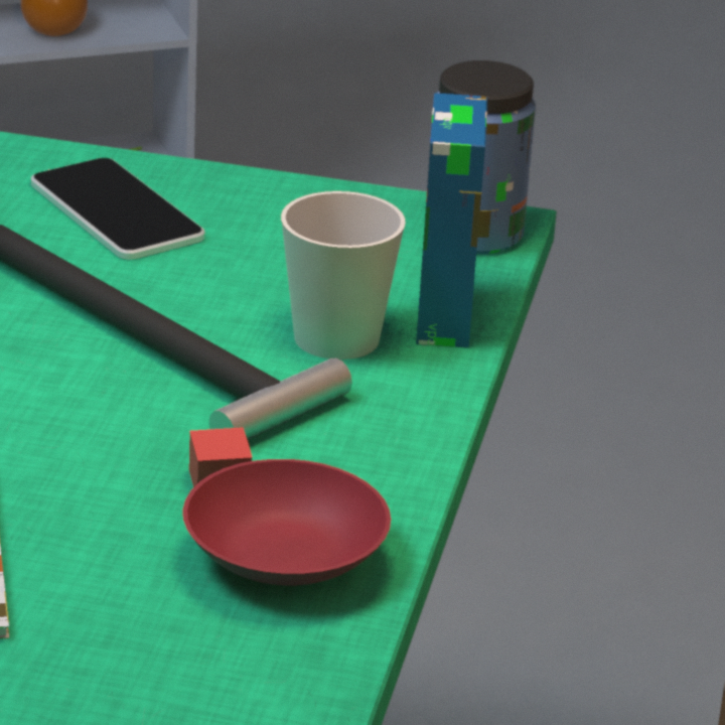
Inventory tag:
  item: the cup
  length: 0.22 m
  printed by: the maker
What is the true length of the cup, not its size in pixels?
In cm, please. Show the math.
Actual size = 22.0 cm (your figure)
There's nothing to calculate: the length is 22.0 cm.
